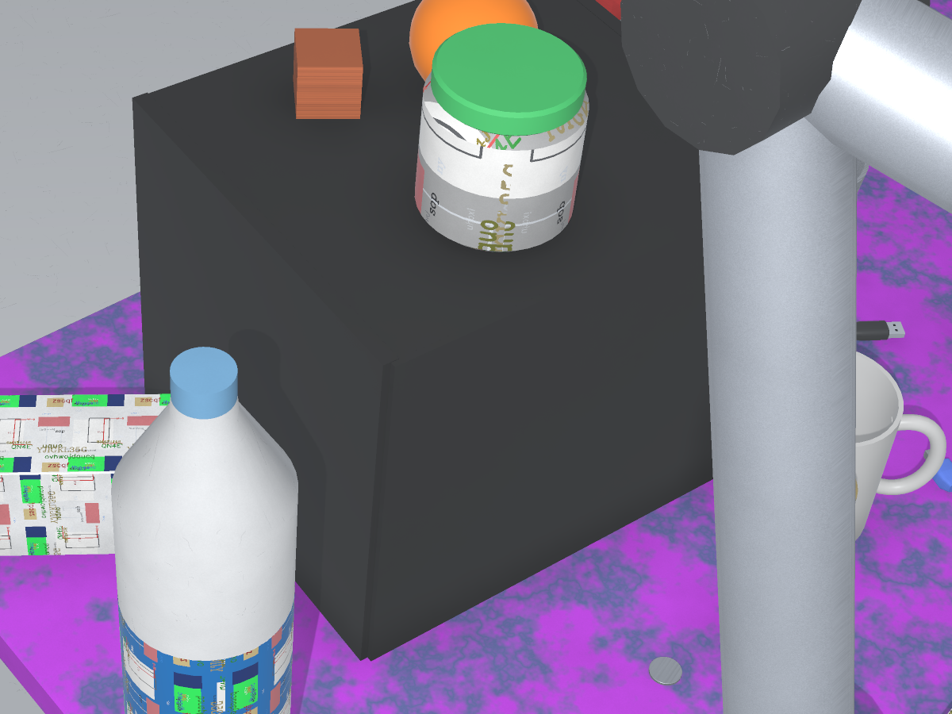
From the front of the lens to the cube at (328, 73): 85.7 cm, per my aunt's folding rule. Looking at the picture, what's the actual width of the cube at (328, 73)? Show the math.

Distance ≈ 85.7 cm (your figure)
Edges: (293, 73), (362, 73)
Apparent size = 362 - 293 = 69 px
Focal length ≈ 2010 px
Actual size = distance × apparent size / focal length = 85.7 × 69 / 2010 = 2.9 cm
